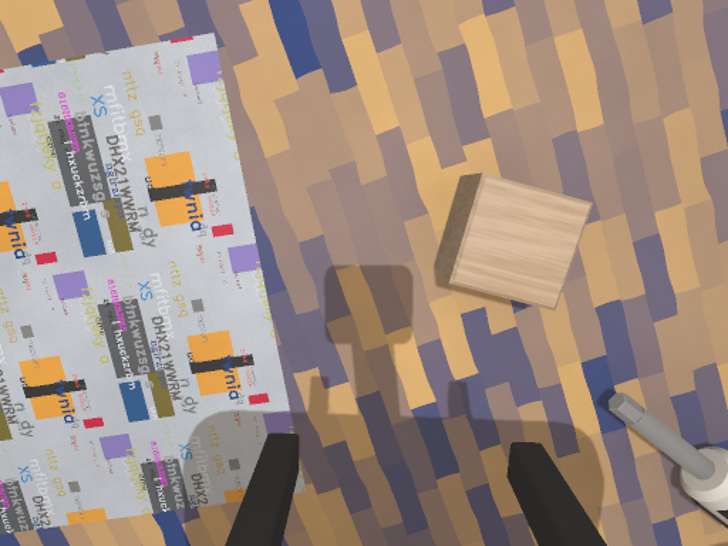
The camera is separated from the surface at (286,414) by 21 centimetres.
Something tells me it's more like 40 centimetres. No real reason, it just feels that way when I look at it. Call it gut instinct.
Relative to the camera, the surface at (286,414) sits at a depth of 21 centimetres.
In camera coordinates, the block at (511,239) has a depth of 16 centimetres.
